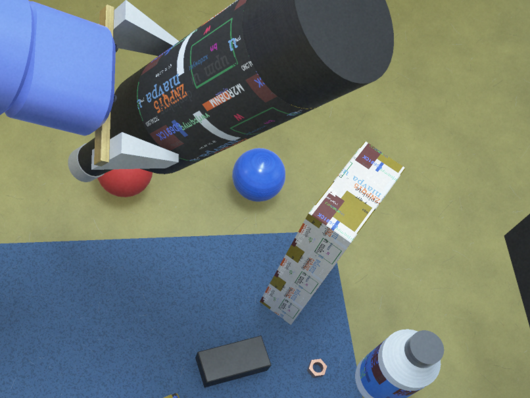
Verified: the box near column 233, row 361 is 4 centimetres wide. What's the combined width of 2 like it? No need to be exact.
8 centimetres
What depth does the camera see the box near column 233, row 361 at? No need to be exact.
81 centimetres
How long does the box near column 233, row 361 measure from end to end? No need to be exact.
8 centimetres
